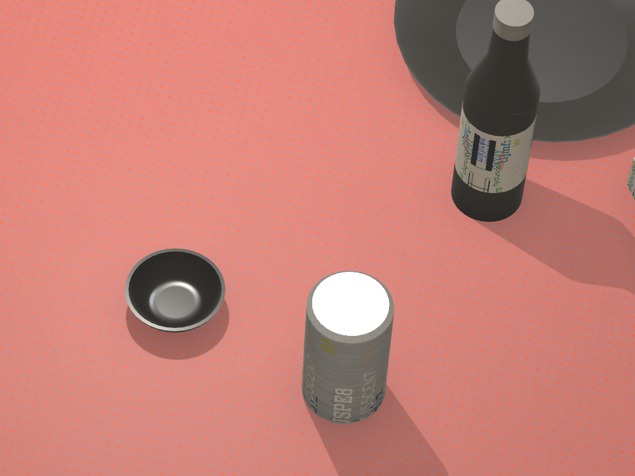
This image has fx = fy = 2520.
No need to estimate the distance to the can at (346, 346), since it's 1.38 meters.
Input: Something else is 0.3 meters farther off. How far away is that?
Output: That would be 1.68 meters.
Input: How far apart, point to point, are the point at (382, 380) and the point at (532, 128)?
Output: Straight line: 0.18 meters.
